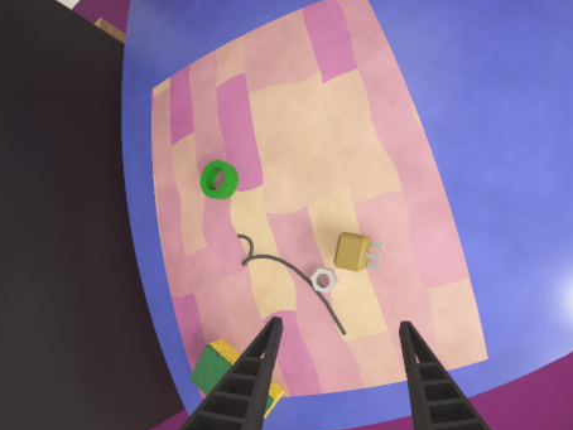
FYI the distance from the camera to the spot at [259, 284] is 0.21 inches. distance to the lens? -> Roughly 15.1 inches. The 0.21 inches figure must have the wrong number or unit.
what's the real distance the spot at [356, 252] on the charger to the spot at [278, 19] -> 14.7 inches.
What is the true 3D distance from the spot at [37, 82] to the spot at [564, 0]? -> 41.6 inches.
